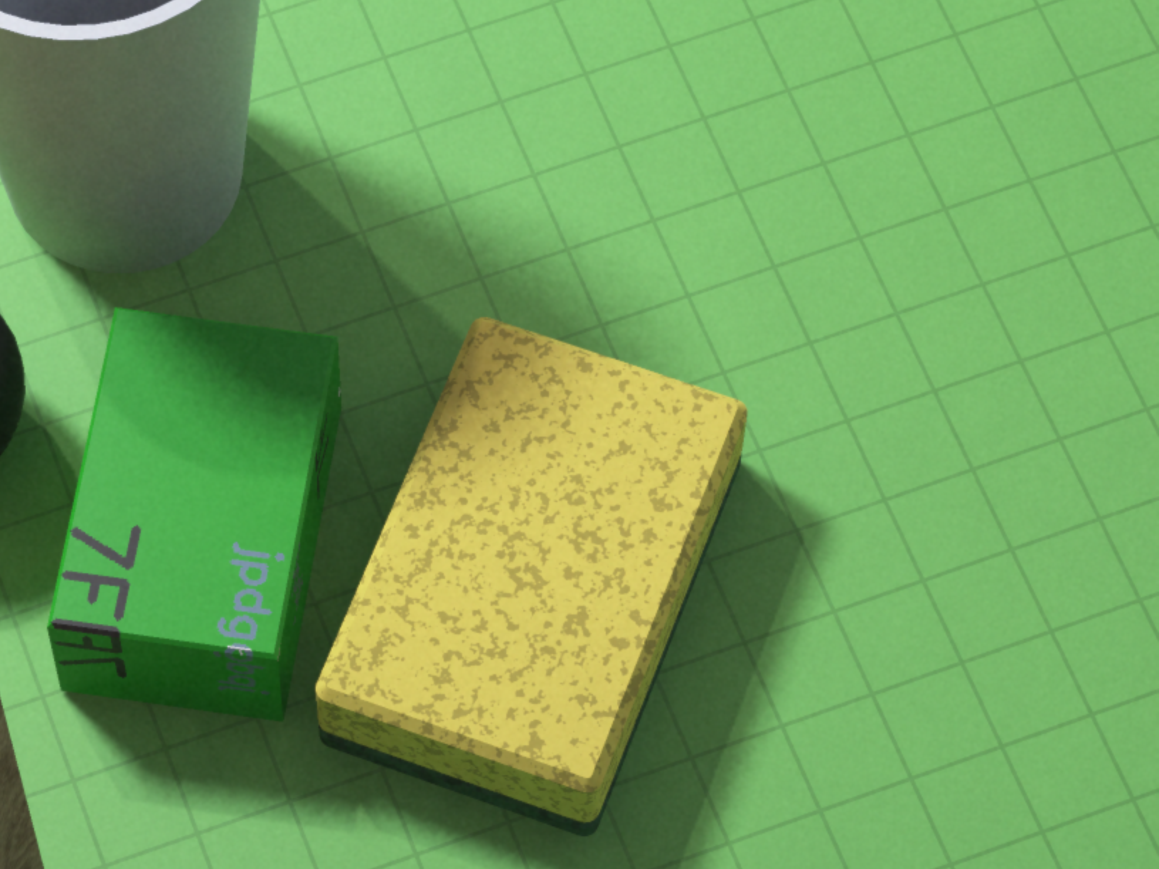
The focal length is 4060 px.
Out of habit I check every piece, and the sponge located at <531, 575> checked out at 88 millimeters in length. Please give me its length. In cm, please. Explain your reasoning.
Physical size = 8.8 cm (your figure)
No estimate is needed, so the answer is 8.8 cm.
